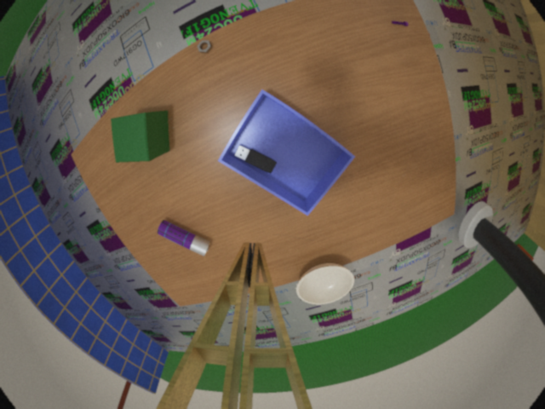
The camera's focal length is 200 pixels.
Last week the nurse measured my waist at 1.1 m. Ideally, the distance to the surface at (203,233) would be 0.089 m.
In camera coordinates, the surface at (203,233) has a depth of 0.256 m.
